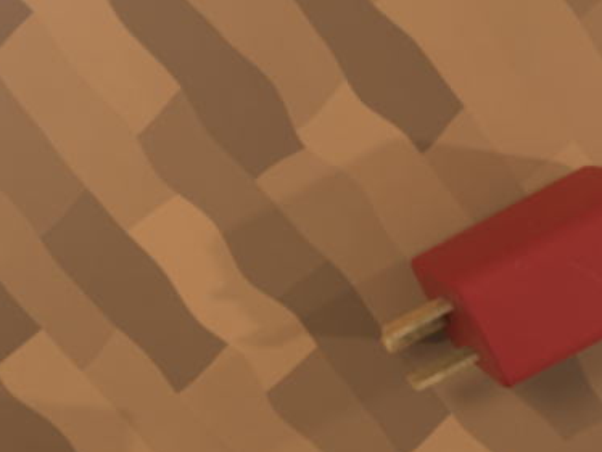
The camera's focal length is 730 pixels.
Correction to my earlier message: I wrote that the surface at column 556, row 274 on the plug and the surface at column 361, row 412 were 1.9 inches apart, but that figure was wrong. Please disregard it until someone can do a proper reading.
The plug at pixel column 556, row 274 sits 6.1 inches from the camera.
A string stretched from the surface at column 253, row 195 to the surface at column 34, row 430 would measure 3.2 inches.
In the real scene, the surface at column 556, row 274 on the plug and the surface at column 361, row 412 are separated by 2.5 inches, point to point.
